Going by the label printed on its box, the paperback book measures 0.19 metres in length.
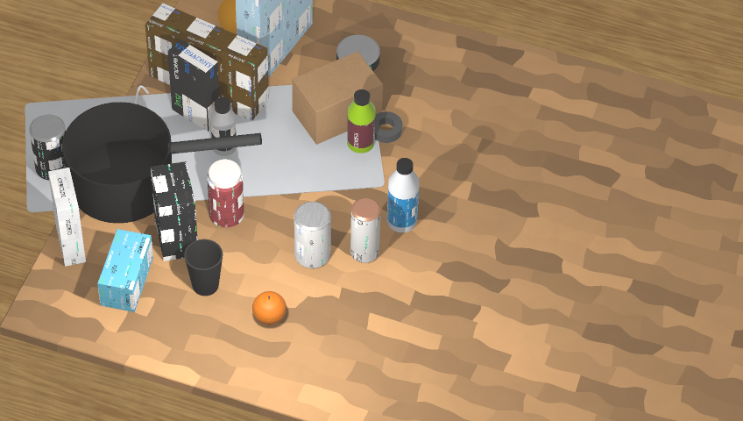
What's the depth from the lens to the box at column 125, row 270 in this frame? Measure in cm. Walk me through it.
Actual span ≈ 14.3 cm
Edge pixels: (113, 307), (137, 232)
Span in the image = √((137 − 113)² + (307 − 232)²) = 79 px
Focal length ≈ 2250 px
Depth = focal length × actual span ÷ span in the image = 2250 × 14.3 ÷ 79 = 407.3 cm
